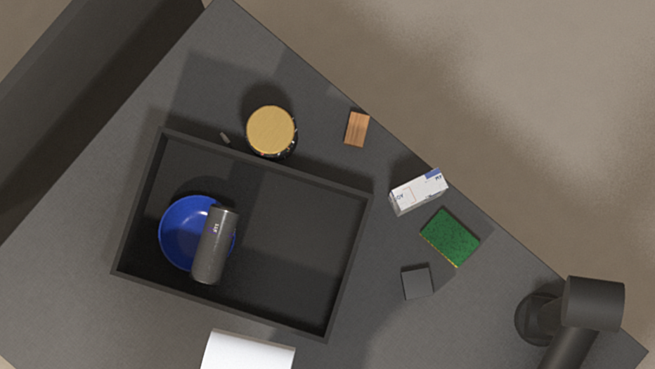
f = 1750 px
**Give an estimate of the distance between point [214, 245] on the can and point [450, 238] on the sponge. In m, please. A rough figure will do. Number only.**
0.4

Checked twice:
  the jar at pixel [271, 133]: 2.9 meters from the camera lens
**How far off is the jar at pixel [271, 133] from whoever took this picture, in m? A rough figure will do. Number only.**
2.9

